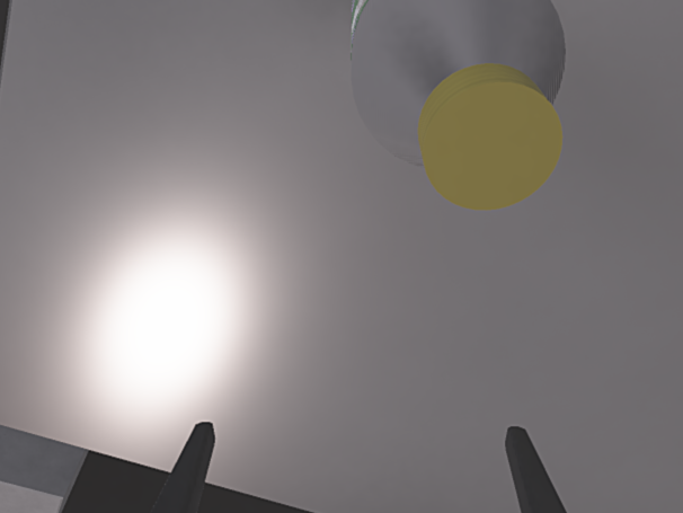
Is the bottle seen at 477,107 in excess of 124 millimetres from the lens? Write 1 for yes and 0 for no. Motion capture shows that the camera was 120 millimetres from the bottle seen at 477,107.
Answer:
0
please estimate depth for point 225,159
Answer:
~312 millimetres
